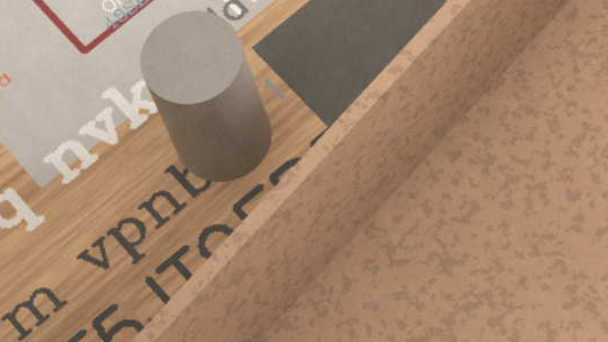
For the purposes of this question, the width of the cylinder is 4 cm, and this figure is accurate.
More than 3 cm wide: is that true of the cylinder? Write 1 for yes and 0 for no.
1
